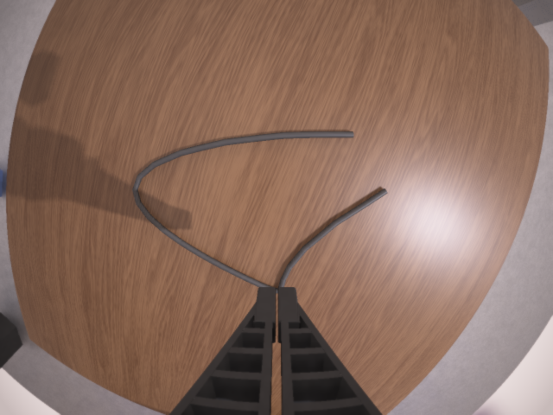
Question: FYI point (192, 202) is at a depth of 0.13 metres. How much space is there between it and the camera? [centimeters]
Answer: 13cm

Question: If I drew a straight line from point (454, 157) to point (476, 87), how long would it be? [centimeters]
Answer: 5.9cm

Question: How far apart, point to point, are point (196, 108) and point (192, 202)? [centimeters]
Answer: 5.1cm

